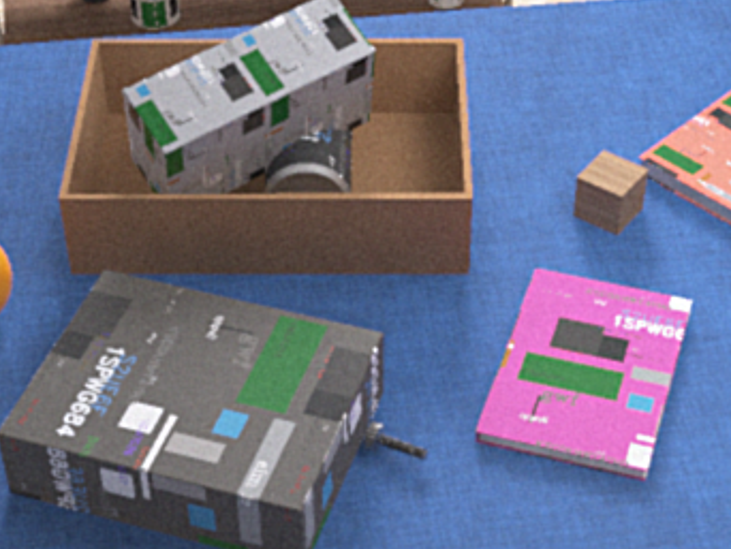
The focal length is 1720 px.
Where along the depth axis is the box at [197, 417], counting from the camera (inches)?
Roughly 43.7 inches from the viewpoint.
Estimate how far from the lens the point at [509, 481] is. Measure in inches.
Roughly 45.1 inches.
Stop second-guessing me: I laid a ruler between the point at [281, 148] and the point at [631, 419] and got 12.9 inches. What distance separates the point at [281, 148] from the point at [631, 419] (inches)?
12.9 inches
